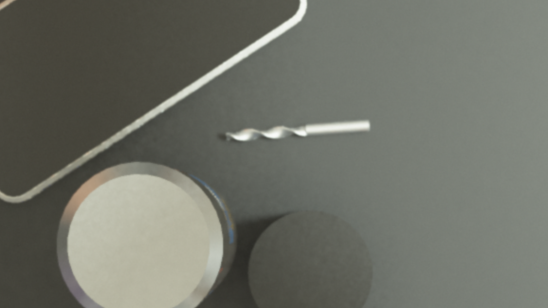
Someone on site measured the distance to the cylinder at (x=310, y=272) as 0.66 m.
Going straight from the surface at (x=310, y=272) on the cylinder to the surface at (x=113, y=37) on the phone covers 0.13 m.
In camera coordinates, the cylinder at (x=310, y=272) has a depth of 0.66 m.
